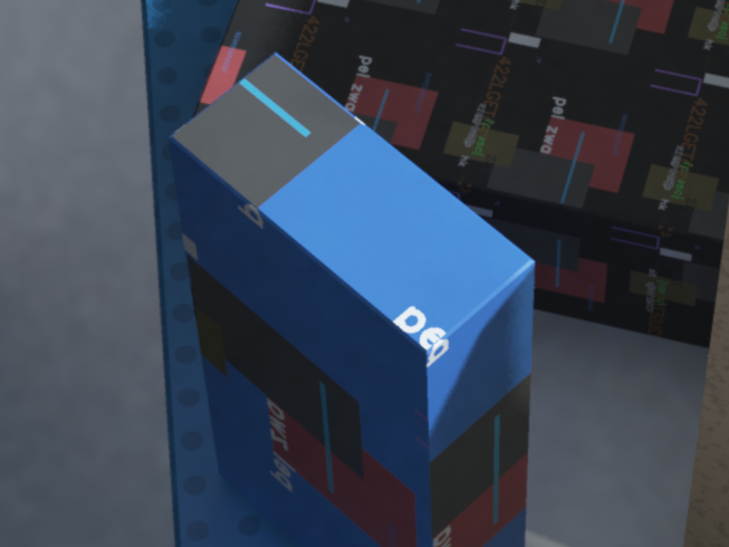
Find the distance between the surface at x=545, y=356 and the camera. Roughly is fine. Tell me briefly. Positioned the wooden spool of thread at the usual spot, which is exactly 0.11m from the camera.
The surface at x=545, y=356 sits about 0.92m away.
